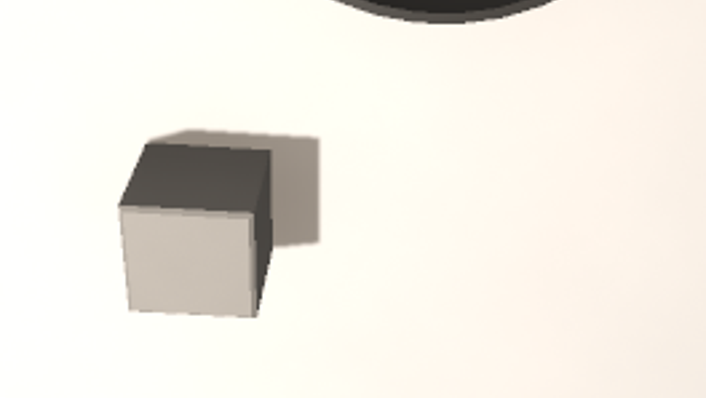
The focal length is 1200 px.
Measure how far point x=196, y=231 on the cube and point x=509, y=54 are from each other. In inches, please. 4 inches.
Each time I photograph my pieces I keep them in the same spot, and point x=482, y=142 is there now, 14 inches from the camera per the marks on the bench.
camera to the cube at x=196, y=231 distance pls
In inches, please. 13.2 inches.
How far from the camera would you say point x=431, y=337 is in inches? 15.6 inches.
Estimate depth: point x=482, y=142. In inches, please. 14 inches.
